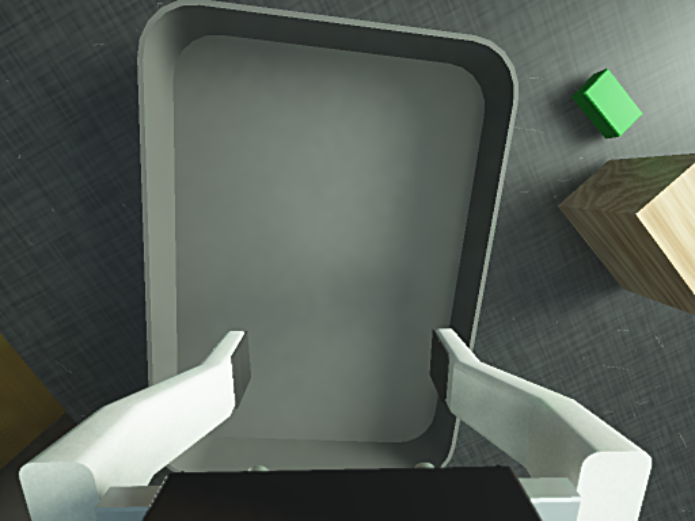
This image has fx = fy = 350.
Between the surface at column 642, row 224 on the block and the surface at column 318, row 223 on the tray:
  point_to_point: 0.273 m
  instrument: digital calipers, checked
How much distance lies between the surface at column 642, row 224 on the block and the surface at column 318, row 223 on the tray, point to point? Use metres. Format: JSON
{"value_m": 0.273}
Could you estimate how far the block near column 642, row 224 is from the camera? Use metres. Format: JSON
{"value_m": 0.276}
